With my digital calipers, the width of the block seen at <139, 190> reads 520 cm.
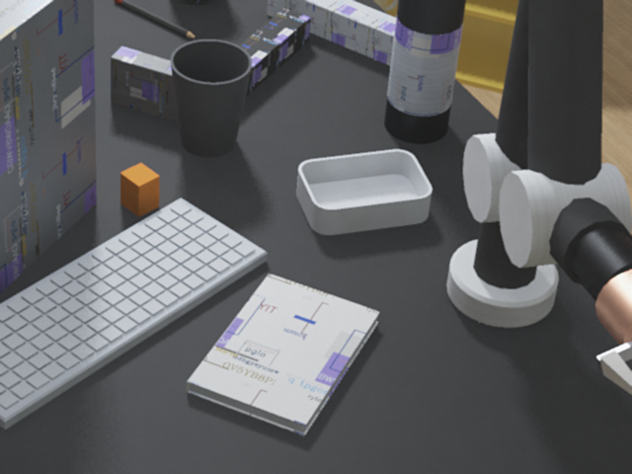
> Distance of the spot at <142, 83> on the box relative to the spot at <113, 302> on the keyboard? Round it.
The distance is about 36 cm.
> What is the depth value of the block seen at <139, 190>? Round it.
The block seen at <139, 190> sits about 182 cm away.
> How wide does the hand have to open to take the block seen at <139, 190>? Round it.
I think there's been a mix-up: it looks like 4 cm, not 520 cm.
